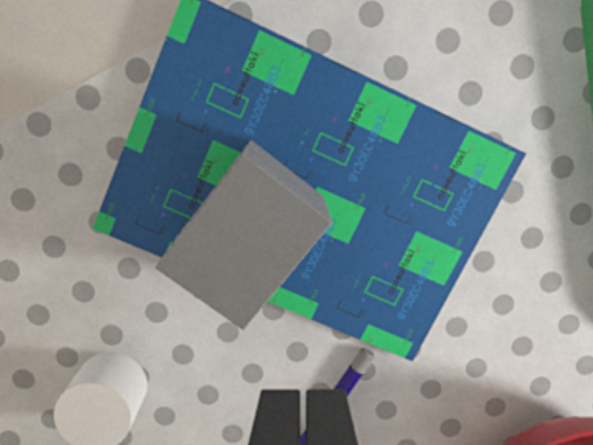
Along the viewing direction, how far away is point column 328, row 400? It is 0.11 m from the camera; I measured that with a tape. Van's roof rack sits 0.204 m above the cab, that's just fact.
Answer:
0.11 m
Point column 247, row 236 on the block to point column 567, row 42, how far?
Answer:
about 0.221 m
